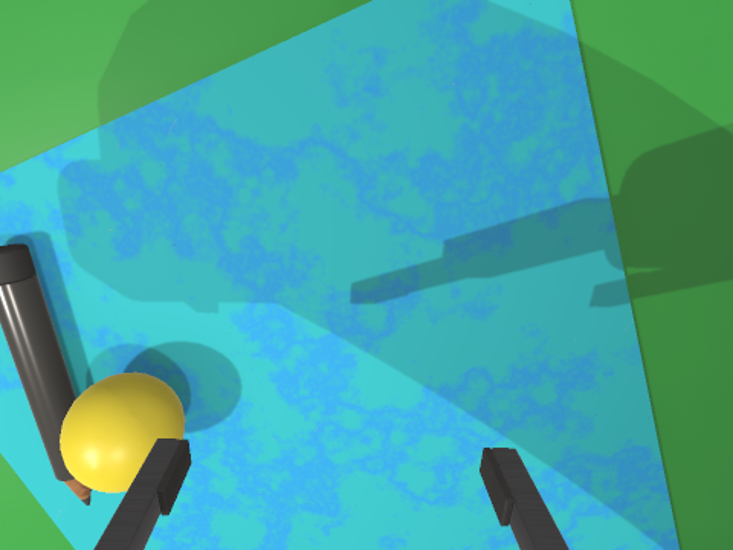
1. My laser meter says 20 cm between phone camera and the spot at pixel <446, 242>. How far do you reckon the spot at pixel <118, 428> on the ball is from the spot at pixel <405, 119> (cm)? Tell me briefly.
I get 17.7 cm.
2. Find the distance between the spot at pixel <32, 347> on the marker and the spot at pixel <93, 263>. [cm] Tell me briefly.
I get 4.7 cm.
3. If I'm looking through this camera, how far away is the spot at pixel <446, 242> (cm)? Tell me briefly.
It's 20 cm.
